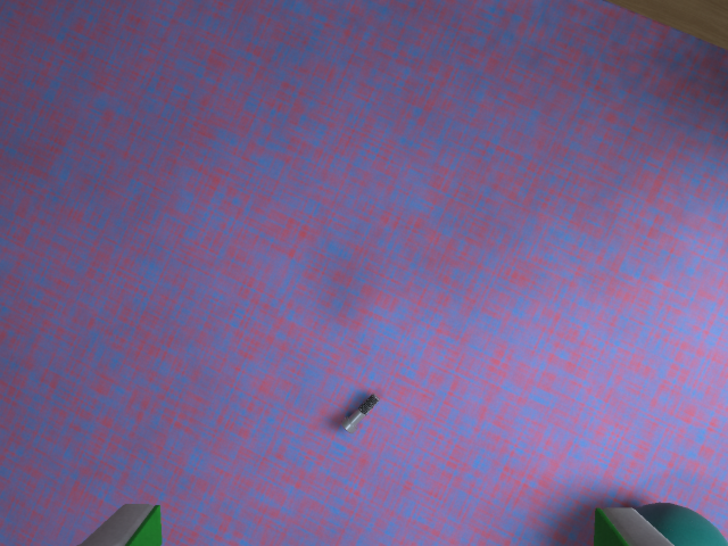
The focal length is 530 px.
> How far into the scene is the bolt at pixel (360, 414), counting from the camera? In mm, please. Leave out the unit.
235
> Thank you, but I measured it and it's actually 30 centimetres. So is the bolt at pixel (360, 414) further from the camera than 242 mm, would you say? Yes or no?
Yes.
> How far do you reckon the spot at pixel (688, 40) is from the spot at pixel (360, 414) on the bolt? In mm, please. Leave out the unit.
284
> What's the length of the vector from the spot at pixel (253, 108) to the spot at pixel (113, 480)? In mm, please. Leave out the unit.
241
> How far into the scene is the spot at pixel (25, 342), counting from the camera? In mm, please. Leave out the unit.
325
